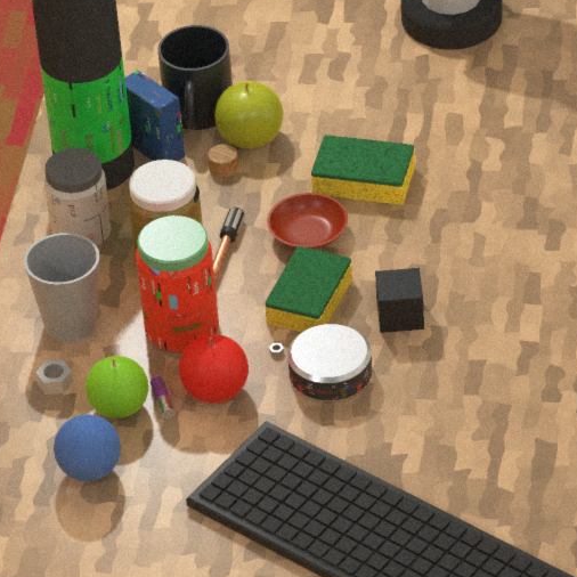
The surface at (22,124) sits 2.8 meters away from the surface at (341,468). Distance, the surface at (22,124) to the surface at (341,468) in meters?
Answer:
2.8 meters
